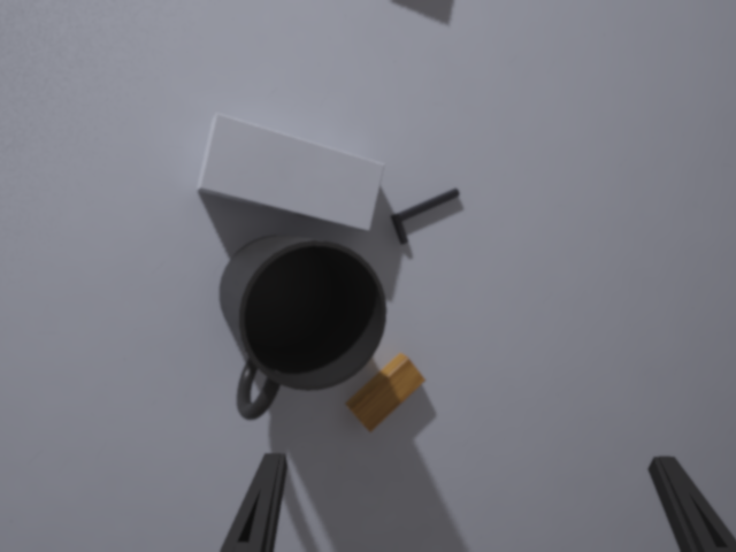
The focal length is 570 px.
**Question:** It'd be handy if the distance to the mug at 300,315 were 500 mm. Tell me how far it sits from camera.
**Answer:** Estimated at 444 mm.

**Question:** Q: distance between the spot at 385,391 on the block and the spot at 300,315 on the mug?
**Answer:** My estimate is 92 mm.

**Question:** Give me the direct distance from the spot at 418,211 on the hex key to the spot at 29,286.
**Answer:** About 284 mm.

